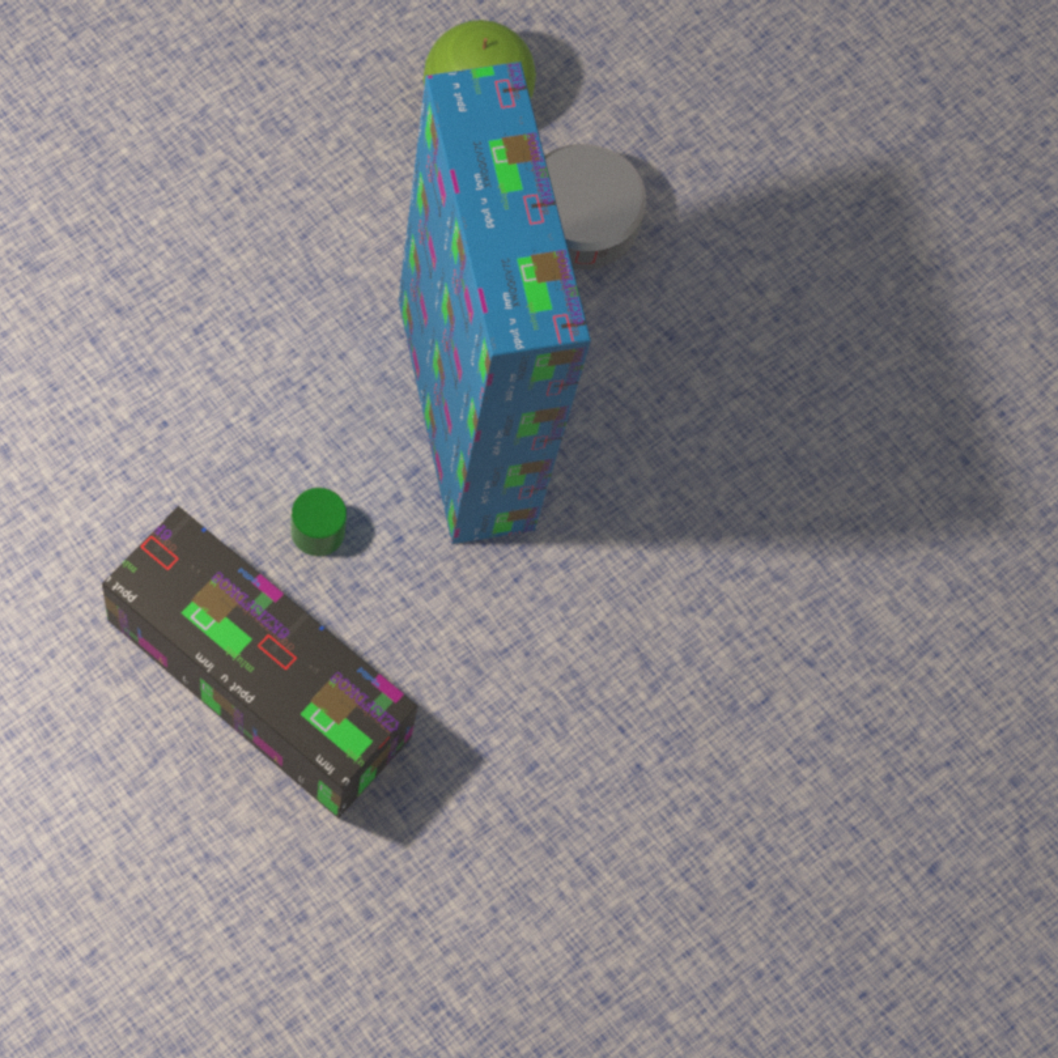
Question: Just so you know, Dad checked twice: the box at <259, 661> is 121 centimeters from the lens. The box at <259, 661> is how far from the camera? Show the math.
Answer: Distance: about 121.0 cm (as stated)
There's nothing to calculate: the depth is 121.0 cm.
